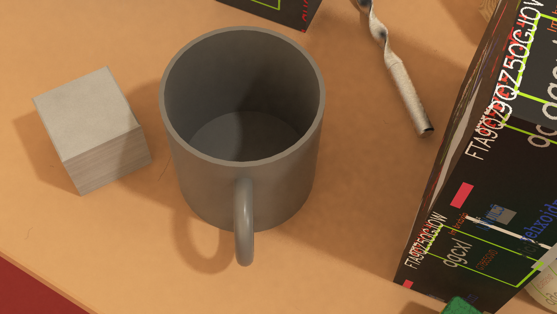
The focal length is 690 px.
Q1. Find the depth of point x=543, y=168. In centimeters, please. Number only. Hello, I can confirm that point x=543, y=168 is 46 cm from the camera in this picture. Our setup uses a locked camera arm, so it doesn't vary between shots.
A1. 46

